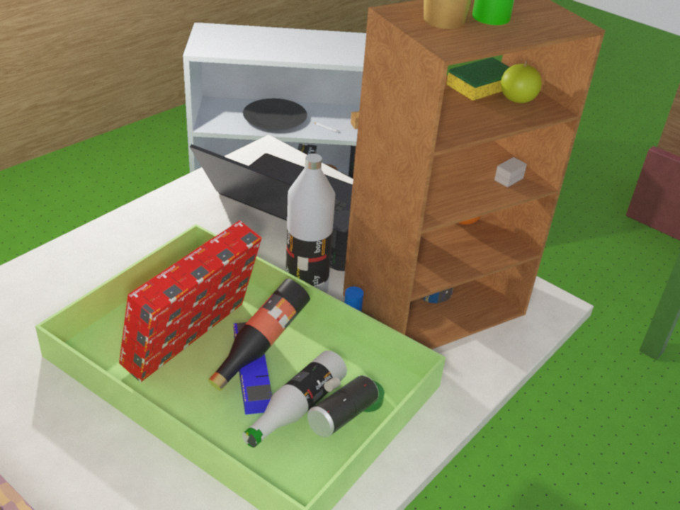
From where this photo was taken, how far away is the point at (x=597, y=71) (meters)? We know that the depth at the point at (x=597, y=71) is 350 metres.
Roughly 4.82 metres. The 350 metres figure must have the wrong number or unit.
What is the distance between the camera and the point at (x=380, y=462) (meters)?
1.34 metres
